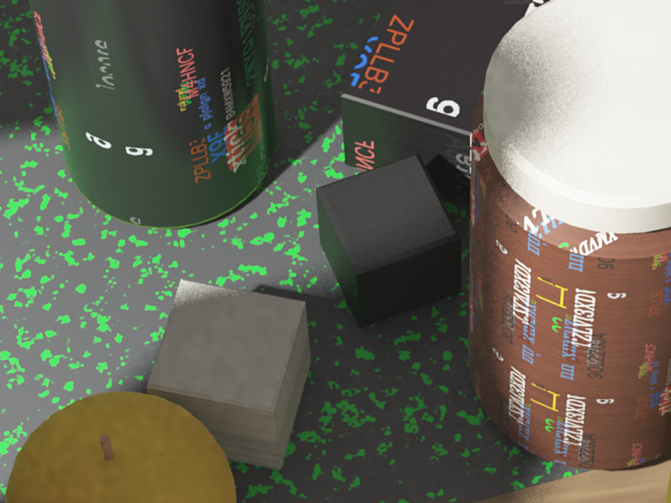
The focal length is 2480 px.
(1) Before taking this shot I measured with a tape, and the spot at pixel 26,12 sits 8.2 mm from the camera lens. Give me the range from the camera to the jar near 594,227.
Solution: 601 mm
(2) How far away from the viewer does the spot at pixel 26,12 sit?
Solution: 8.2 mm can't be right. It looks like about 803 mm.
